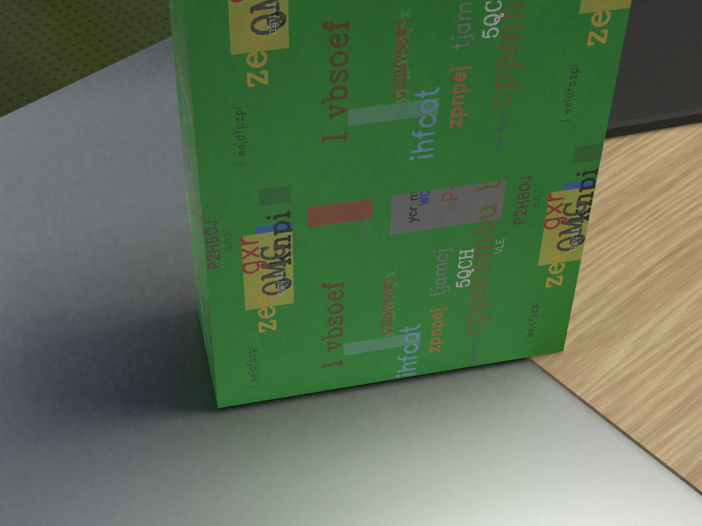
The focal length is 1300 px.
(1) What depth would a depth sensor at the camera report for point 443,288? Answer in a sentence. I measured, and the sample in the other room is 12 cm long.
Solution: The depth at point 443,288 is 53.2 cm.
